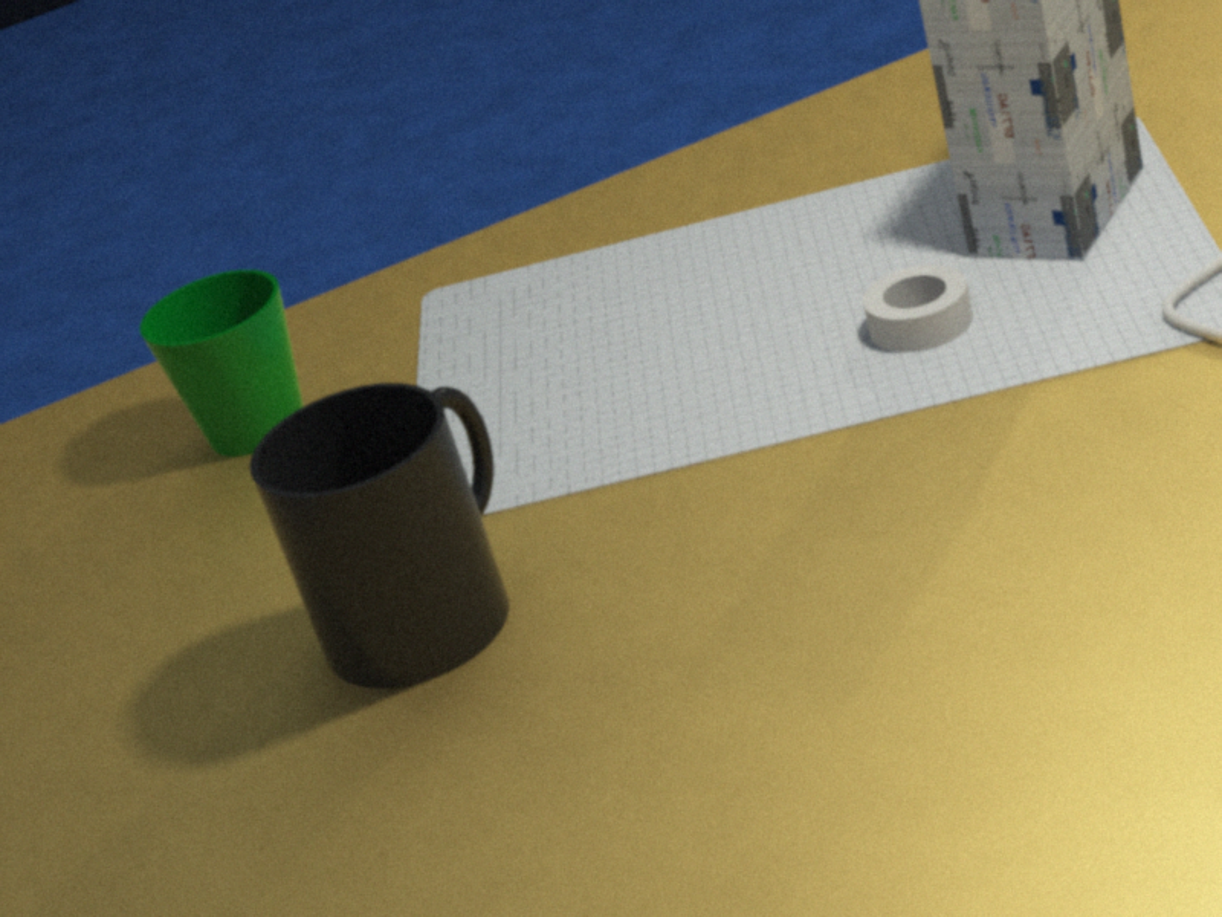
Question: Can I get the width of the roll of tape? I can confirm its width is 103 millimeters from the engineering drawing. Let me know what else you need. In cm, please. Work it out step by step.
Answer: True size = 10.3 cm (given)
There's nothing to calculate: the width is 10.3 cm.
